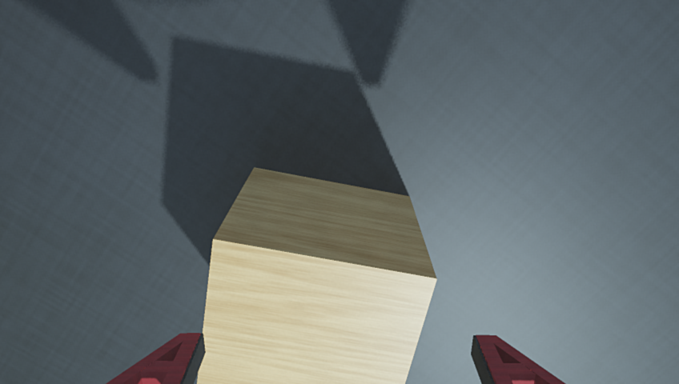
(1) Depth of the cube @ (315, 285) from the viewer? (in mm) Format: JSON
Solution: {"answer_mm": 130}
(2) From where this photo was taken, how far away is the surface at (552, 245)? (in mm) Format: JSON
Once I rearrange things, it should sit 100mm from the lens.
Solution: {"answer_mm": 192}
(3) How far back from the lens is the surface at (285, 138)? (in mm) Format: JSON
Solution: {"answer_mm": 177}
